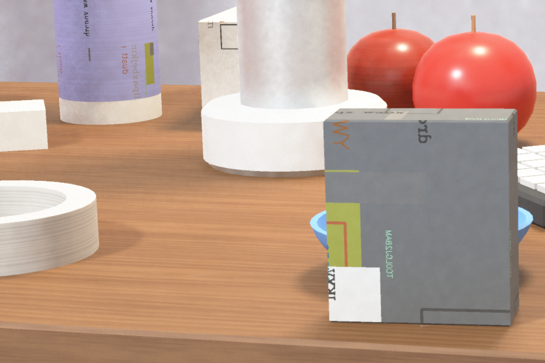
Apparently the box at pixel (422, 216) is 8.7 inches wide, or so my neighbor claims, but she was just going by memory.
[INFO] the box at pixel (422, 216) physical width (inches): 3
